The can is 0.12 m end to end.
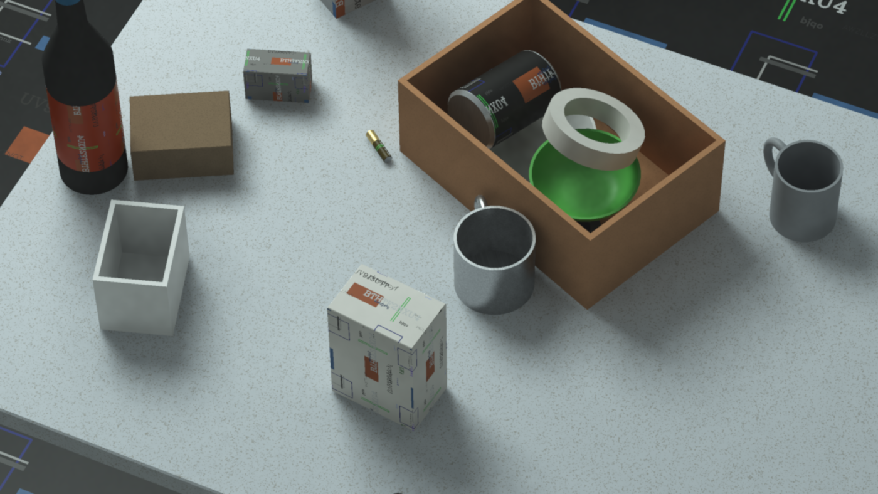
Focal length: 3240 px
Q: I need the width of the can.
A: 0.07 m wide.
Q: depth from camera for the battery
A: The depth is 3.59 m.
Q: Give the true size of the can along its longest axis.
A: No need to estimate: it's 0.12 m.
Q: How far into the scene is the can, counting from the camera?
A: 3.5 m from the camera.
